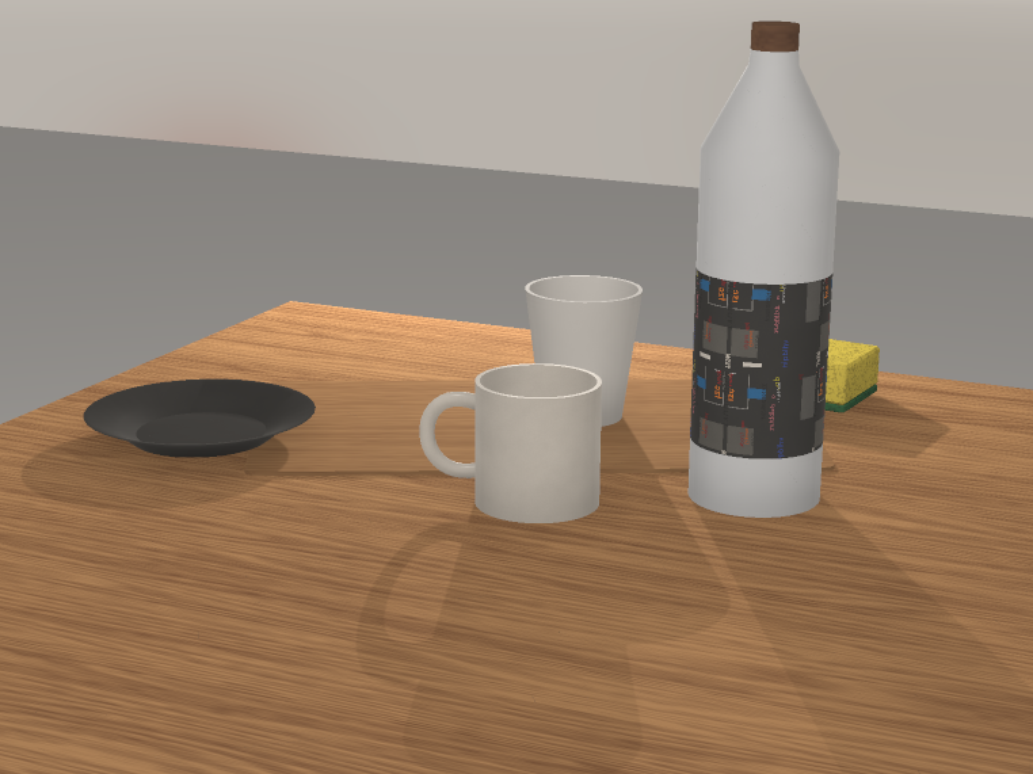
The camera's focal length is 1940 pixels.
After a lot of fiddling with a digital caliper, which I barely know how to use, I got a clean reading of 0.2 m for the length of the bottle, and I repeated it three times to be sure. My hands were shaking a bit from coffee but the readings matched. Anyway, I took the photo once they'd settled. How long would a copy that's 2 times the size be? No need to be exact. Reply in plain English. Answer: Going by the figure you gave, it's 0.4 m.
